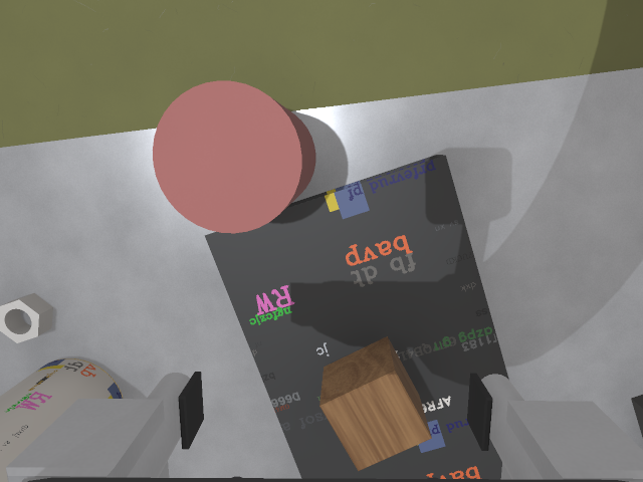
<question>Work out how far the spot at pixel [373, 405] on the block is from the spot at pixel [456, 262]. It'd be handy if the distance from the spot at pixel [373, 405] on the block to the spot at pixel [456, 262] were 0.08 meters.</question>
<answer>Approx. 0.09 meters.</answer>
